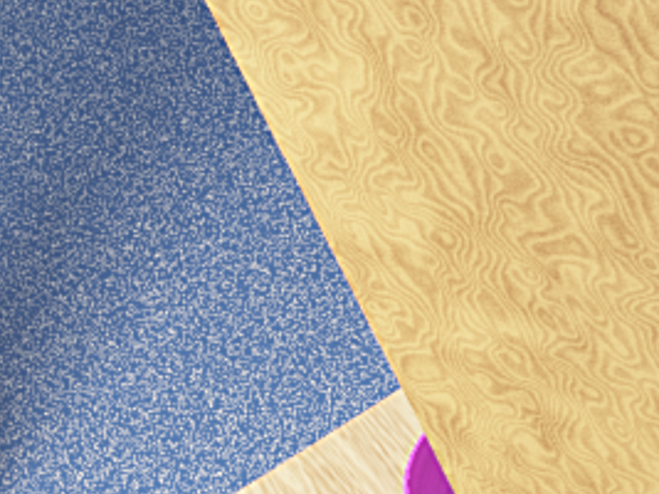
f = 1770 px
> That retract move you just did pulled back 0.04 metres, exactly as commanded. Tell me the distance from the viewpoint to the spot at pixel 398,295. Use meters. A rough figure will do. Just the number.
0.73
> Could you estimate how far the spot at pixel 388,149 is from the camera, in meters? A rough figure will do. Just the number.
0.66
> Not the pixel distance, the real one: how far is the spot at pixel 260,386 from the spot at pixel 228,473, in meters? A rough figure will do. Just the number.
0.19
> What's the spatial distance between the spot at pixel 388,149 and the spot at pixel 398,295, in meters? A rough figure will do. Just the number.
0.09
